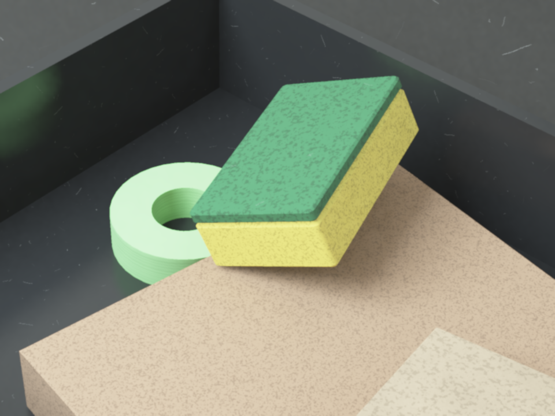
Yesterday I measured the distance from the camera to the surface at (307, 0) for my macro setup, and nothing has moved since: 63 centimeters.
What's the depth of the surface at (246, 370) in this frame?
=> 41.3 centimeters
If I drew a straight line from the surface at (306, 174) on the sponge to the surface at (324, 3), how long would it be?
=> 21.7 centimeters
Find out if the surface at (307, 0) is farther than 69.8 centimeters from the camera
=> no
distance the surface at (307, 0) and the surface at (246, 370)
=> 26.2 centimeters
